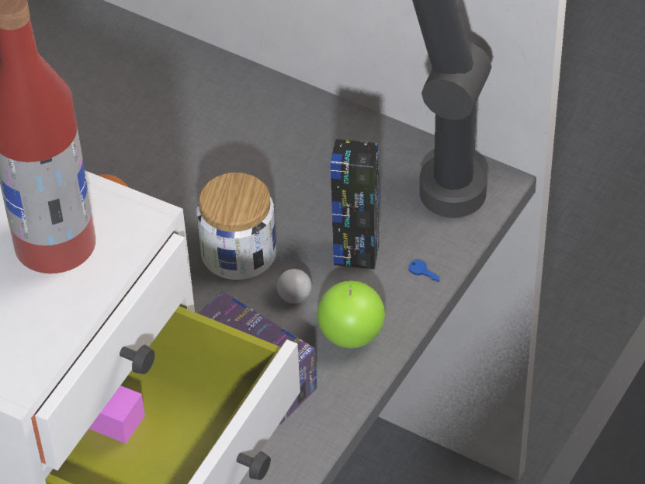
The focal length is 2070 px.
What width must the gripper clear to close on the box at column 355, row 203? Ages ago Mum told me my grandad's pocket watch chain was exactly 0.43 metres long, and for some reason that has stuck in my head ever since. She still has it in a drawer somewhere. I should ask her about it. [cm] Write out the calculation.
Distance from the camera ≈ 233.9 cm
Edges: (331, 204), (378, 204)
Apparent size = 378 - 331 = 47 px
Physical size = distance from the camera · apparent size / focal length = 233.9 · 47 / 2070 = 5.3 cm
